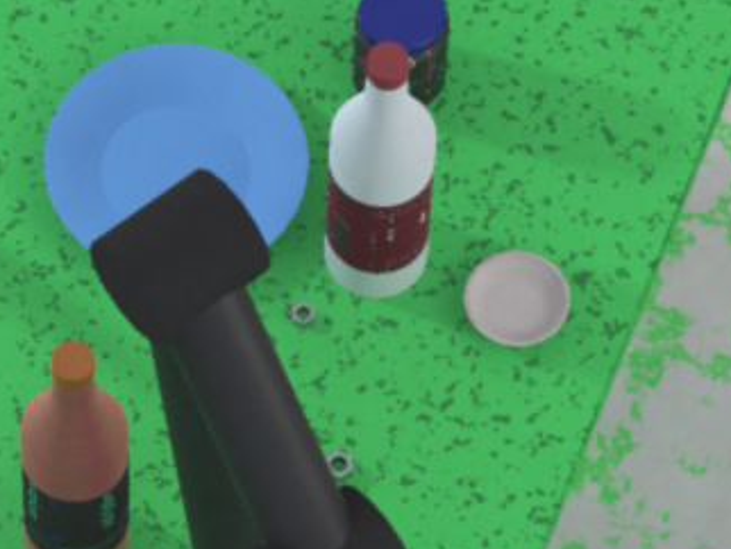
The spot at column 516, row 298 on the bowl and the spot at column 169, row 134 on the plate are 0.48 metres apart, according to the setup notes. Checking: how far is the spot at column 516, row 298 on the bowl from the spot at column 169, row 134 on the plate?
It comes to 0.48 metres.
